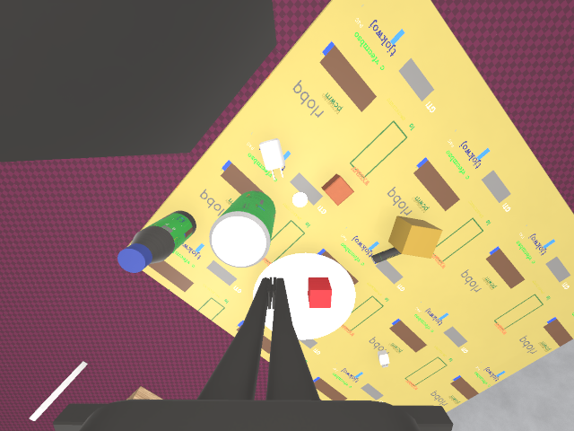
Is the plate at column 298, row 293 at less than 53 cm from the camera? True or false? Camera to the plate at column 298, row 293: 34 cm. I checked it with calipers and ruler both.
true
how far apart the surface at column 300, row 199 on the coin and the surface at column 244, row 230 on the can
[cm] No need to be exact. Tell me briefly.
12 cm
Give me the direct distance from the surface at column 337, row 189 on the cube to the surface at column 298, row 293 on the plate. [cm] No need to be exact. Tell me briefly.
17 cm
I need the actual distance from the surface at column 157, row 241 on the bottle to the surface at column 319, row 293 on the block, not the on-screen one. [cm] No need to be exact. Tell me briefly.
It comes to 21 cm.
